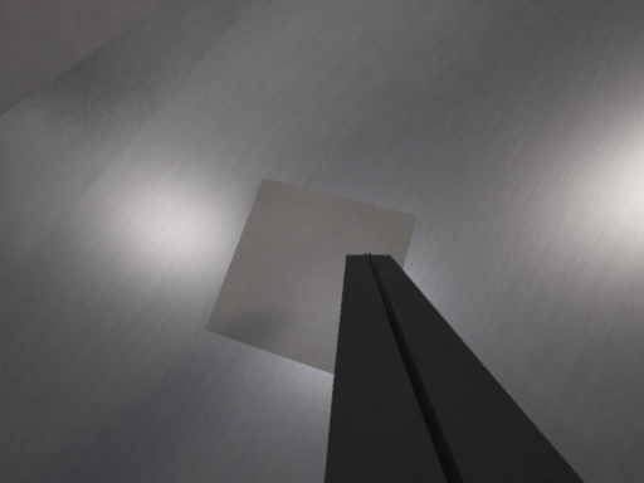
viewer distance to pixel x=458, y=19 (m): 0.2
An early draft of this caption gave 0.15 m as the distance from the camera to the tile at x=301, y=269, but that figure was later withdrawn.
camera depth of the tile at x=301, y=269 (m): 0.16
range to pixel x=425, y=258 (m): 0.16
